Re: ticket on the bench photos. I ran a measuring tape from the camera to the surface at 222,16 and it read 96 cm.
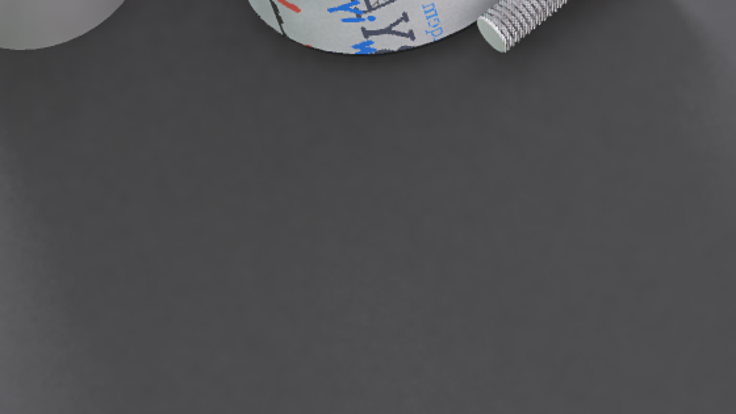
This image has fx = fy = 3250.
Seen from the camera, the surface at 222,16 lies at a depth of 96 cm.
